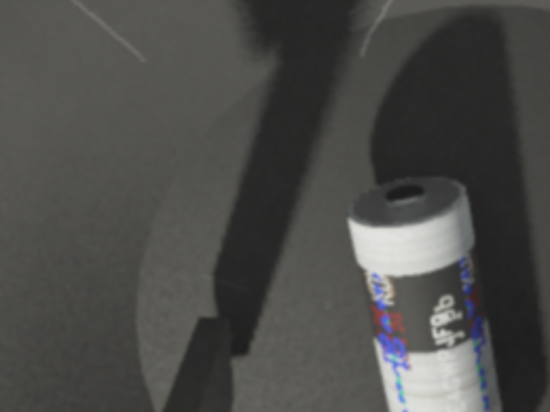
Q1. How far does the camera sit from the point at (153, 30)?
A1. 13.4 cm

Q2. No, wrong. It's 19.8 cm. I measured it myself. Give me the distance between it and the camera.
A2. 19.8 cm

